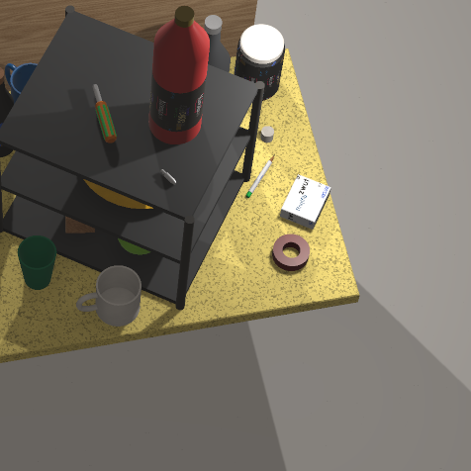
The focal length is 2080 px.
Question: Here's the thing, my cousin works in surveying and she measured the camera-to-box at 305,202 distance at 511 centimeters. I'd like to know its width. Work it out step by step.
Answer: Distance ≈ 511.0 cm (your figure)
Edges: (288, 194), (322, 209)
Apparent span = √((322 - 288)² + (209 - 194)²) = 37 px
Real span = distance · apparent span / focal length = 511.0 · 37 / 2080 = 9.1 cm
